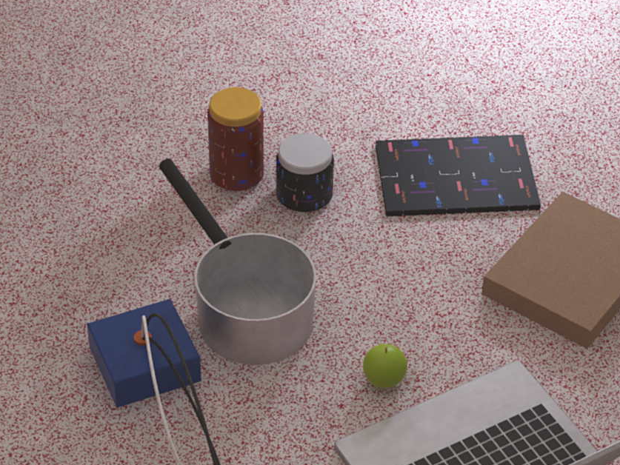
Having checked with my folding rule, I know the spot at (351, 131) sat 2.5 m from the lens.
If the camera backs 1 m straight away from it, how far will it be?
That would be 3.5 m.
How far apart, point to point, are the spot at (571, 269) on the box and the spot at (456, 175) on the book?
I get 0.25 m.
